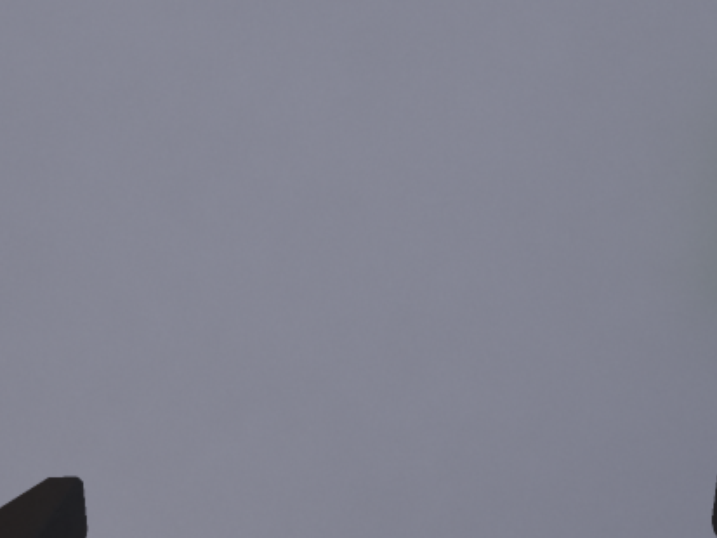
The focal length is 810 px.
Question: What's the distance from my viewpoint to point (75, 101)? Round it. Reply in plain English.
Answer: Depth: 20 cm.

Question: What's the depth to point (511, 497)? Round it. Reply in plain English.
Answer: About 24 cm.

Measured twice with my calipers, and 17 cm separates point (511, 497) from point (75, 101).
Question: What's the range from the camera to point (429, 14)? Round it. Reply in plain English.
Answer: 21 cm.

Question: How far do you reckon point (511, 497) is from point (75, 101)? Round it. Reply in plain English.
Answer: 17 cm

